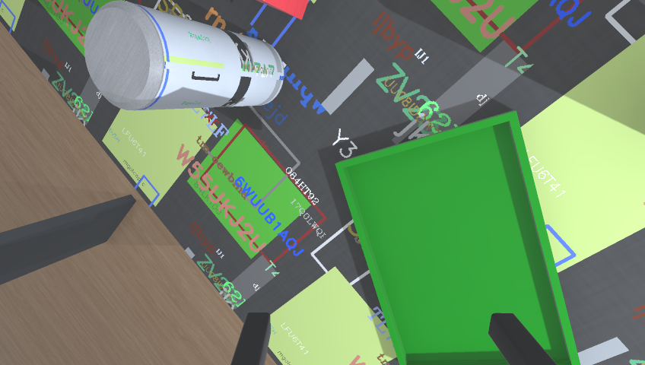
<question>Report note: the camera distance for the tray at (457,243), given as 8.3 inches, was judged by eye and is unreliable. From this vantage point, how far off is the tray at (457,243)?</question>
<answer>10.2 inches</answer>
